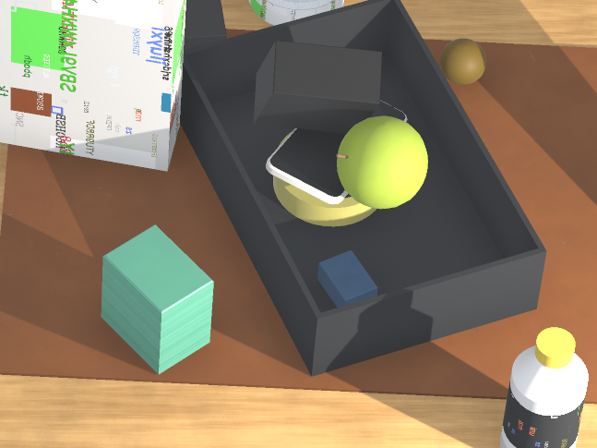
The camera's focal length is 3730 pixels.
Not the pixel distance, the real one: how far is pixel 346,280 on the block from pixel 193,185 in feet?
0.6 ft.
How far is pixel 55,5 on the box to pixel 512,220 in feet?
1.3 ft.
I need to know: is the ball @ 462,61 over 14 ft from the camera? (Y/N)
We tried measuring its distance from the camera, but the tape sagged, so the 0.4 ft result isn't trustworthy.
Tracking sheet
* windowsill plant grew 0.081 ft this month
N.
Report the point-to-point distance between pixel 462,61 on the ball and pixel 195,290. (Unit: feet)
1.2 ft.
